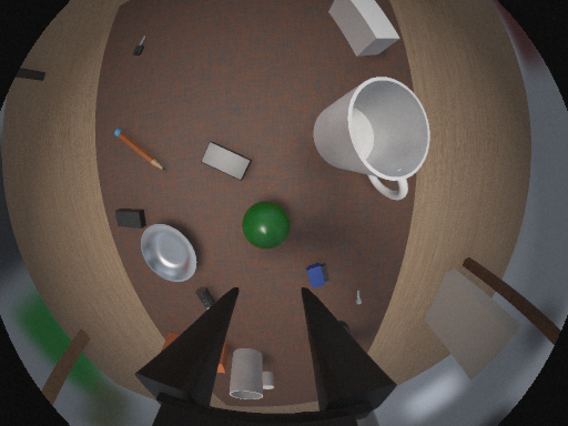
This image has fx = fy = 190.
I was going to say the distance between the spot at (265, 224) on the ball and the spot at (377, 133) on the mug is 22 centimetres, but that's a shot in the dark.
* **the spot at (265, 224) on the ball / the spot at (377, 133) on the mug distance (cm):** 18.5
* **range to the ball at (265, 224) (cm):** 19.2
